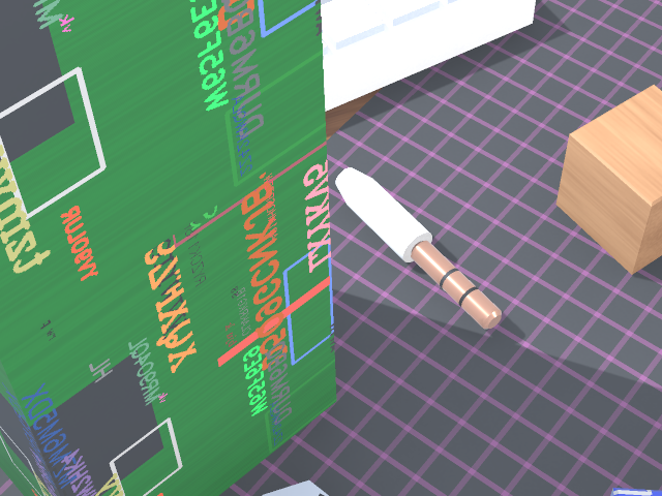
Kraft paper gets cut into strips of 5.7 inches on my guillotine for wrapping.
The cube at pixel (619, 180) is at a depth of 12.2 inches.
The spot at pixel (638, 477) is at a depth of 11.5 inches.
